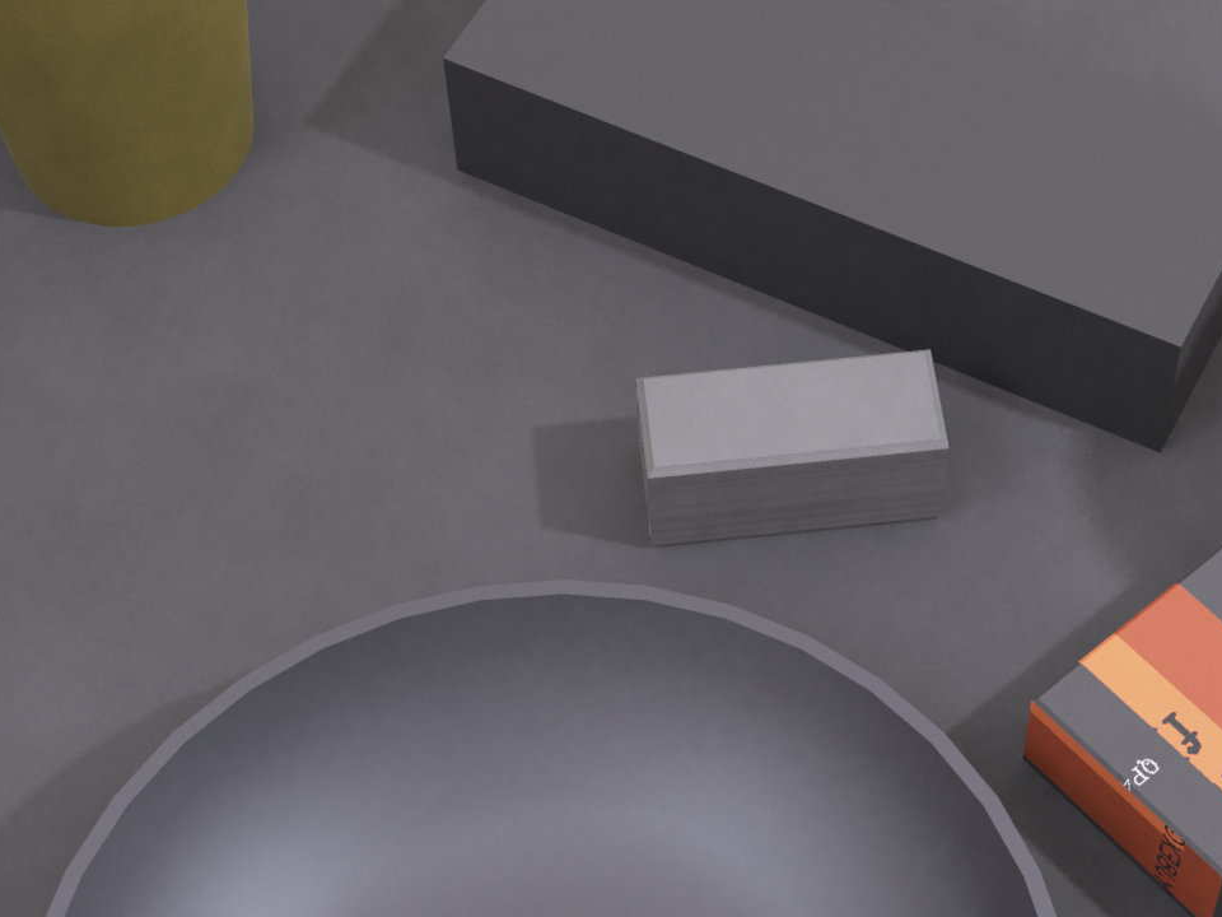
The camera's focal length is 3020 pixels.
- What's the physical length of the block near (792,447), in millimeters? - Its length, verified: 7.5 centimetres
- 75 millimetres.
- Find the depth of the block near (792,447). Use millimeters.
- Approximately 743 millimetres.
